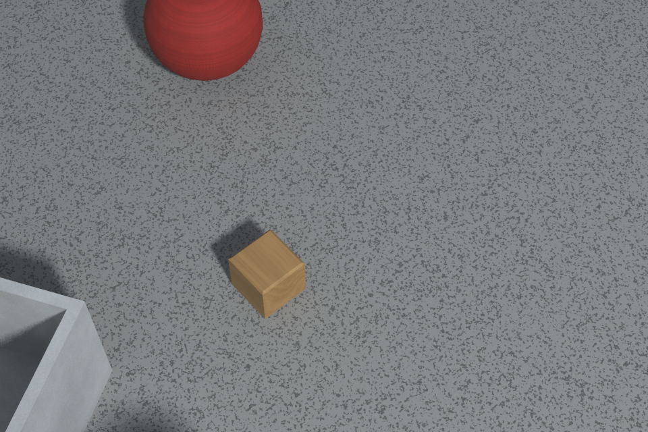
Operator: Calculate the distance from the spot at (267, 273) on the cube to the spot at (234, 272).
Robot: Roughly 0.8 inches.
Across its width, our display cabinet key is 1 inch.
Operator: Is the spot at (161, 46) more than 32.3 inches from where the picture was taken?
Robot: No.
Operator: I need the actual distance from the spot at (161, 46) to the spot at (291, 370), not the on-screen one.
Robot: Roughly 8.3 inches.
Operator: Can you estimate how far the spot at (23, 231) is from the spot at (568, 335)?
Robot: Roughly 12.2 inches.
